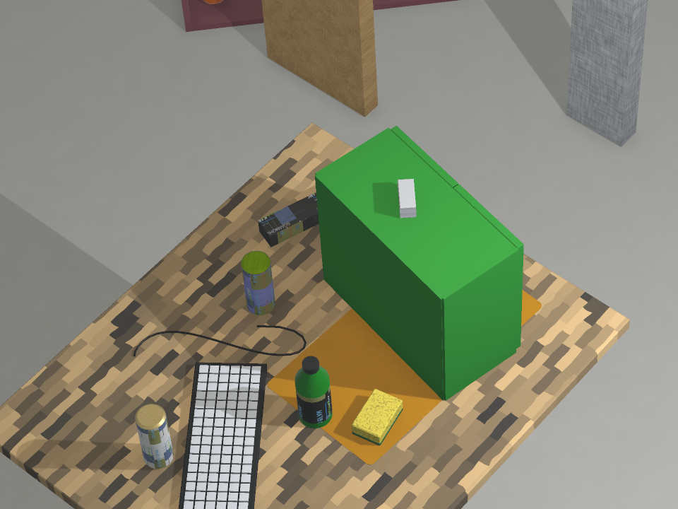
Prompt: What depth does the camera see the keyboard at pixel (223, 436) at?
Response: 3.9 m

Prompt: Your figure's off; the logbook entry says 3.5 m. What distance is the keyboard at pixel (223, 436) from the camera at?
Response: 3.5 m

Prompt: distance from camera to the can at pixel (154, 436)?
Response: 3.4 m

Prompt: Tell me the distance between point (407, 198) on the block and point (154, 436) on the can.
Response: 0.5 m

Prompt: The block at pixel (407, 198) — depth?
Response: 3.4 m

